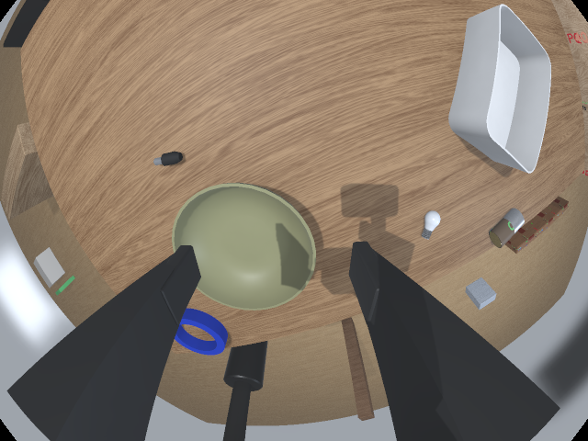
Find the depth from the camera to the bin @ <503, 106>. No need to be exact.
17 cm.

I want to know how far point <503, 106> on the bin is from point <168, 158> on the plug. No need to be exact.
43 cm.

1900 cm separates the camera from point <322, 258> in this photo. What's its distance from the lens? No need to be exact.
I think there's been a mix-up: it looks like 27 cm, not 1900 cm.

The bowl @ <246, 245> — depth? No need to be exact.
26 cm.

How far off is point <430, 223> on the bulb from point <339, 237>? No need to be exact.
11 cm.

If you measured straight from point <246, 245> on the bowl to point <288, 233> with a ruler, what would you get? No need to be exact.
5 cm.

